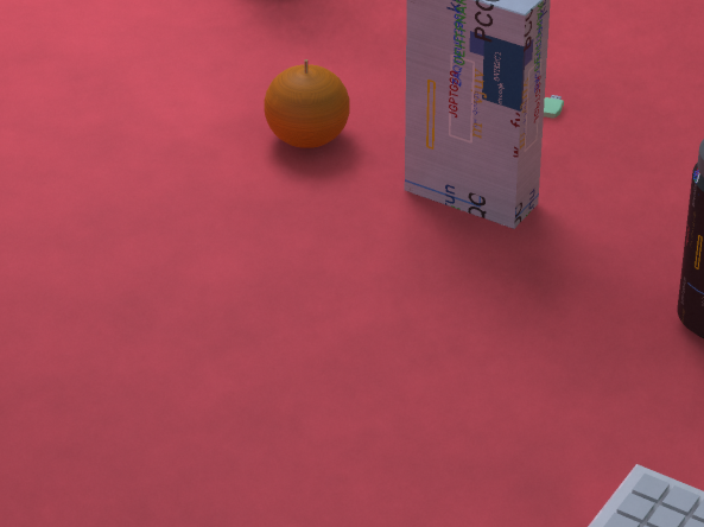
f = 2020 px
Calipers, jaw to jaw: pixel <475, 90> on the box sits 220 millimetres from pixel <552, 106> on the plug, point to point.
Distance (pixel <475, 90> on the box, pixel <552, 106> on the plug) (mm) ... 220
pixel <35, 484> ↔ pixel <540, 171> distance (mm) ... 567
